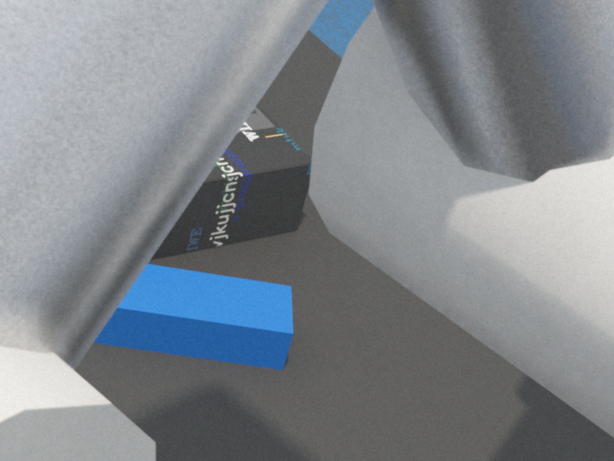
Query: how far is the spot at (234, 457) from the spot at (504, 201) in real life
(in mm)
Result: Approximately 278 mm
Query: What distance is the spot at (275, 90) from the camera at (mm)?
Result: Approximately 758 mm
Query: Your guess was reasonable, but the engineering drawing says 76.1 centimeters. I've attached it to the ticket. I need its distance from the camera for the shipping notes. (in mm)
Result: 761 mm
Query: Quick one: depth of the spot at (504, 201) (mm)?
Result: Approximately 279 mm
